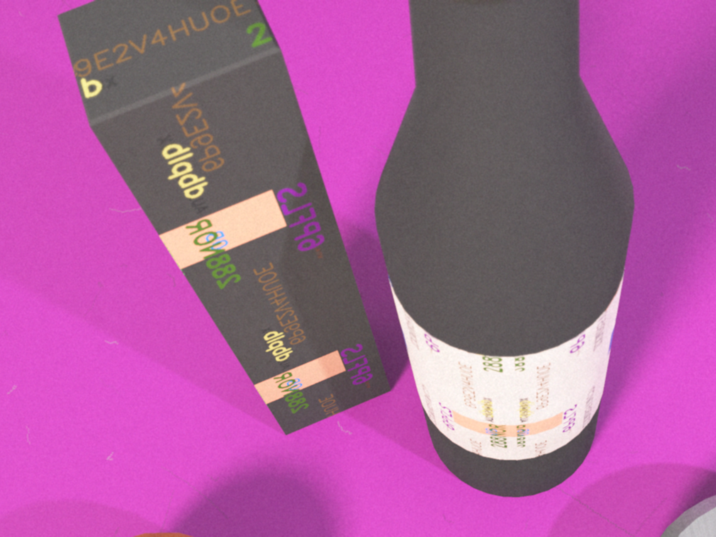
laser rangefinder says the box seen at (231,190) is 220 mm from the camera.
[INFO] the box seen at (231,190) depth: 220 mm
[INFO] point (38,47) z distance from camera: 466 mm
